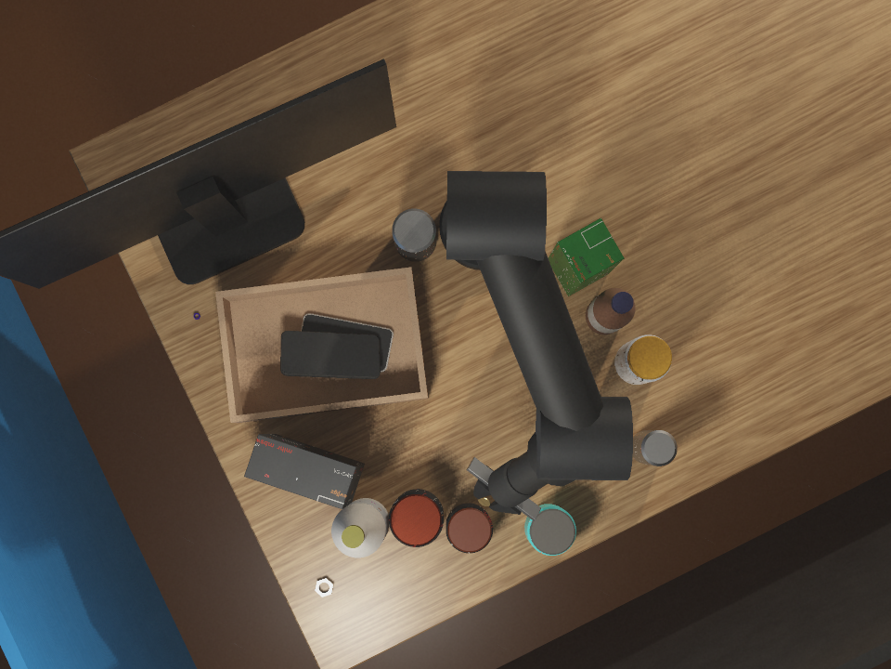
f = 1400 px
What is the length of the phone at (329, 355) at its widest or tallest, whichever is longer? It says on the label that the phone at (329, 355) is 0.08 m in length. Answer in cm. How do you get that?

Physical span ≈ 8.0 cm (as stated)
Answer: 8.0 cm
